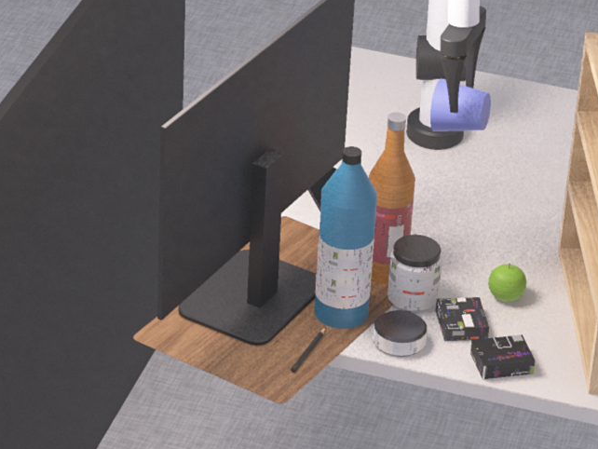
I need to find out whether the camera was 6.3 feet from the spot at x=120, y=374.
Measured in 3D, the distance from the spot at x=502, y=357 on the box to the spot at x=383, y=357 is 0.6 feet.
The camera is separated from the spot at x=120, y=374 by 16.3 feet.
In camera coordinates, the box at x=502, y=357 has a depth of 13 feet.
